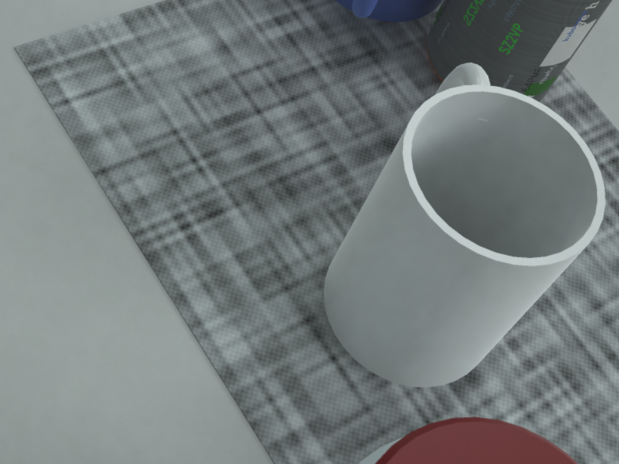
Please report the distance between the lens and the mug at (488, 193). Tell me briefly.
Depth: 17.6 inches.
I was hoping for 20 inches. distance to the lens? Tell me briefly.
It's about 17.6 inches away.
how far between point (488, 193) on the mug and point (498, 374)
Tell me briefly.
My estimate is 3 inches.
